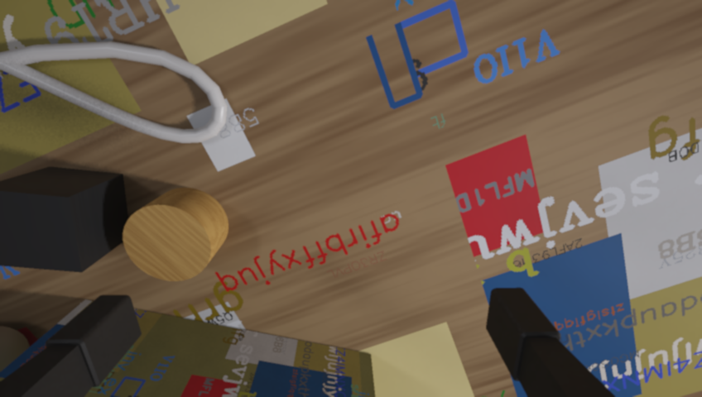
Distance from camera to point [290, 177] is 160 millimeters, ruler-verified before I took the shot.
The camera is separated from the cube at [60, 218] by 129 millimeters.
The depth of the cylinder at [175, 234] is 143 millimeters.
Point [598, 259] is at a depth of 180 millimeters.
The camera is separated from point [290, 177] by 160 millimeters.
